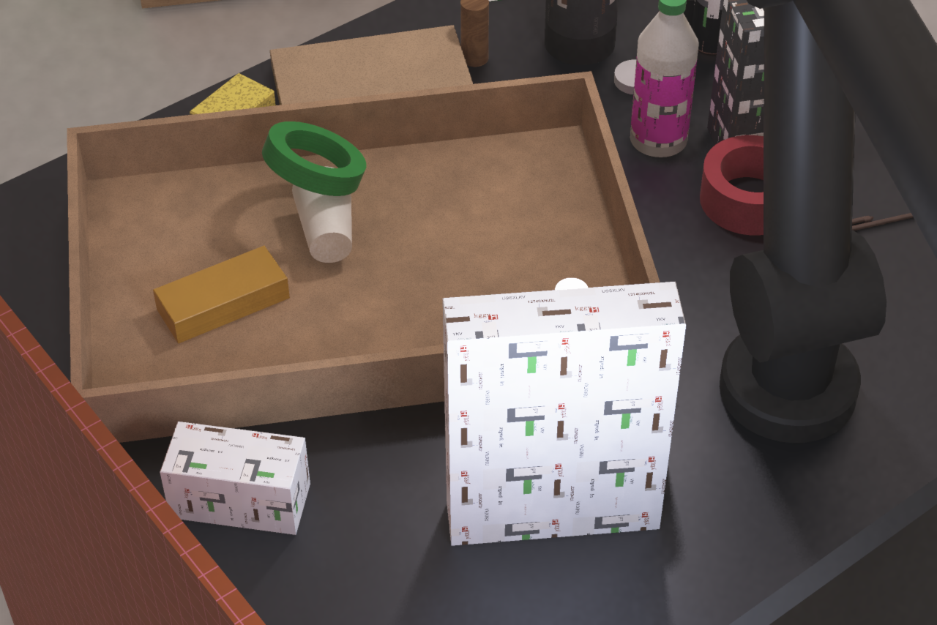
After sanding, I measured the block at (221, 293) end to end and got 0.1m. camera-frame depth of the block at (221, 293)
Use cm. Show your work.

Physical span ≈ 10.0 cm (your figure)
Opposite edges: (161, 318), (281, 270)
Span in the image = sqrt((281 - 161)^2 + (318 - 270)^2) = 129 px
Focal length ≈ 1780 px
Depth = focal length * physical span / span in the image = 1780 * 10.0 / 129 = 138.0 cm
